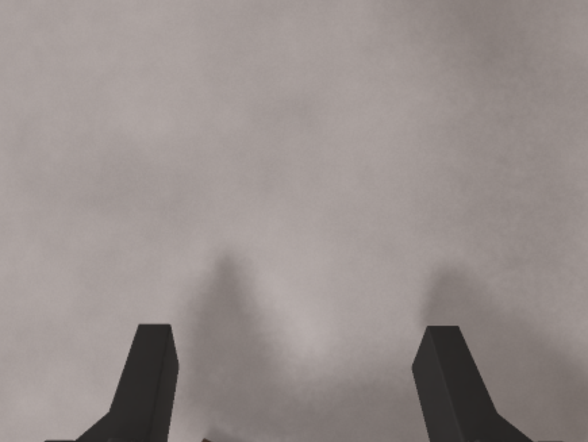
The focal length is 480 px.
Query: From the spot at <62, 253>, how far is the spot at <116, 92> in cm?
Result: Roughly 7.3 cm
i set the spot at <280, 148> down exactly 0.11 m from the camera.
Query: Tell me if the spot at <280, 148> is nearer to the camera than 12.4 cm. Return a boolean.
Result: True
